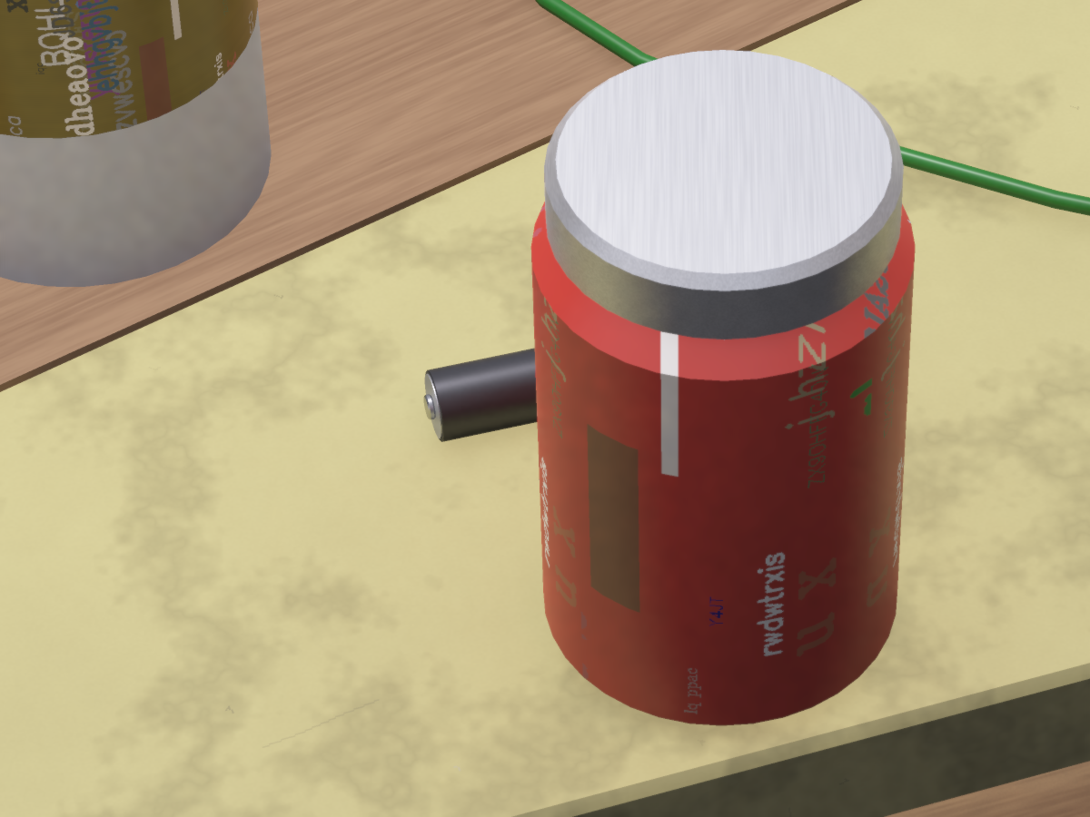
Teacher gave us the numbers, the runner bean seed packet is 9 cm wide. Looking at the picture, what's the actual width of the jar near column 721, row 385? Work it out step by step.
Depth ≈ 73.8 cm
Edges: (536, 378), (906, 397)
Apparent span = √((906 − 536)² + (397 − 378)²) = 370 px
Focal length ≈ 4260 px
True span = depth × apparent span ÷ focal length = 73.8 × 370 ÷ 4260 = 6.4 cm
